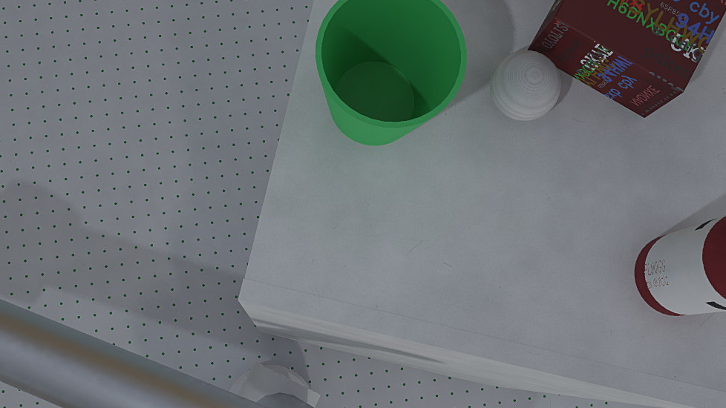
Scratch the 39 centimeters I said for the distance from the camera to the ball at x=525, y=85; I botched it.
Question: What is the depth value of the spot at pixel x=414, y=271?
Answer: around 51.4 centimeters

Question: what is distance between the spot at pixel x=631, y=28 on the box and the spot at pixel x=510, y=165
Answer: around 10 centimeters

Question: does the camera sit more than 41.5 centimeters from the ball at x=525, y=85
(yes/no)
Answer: yes

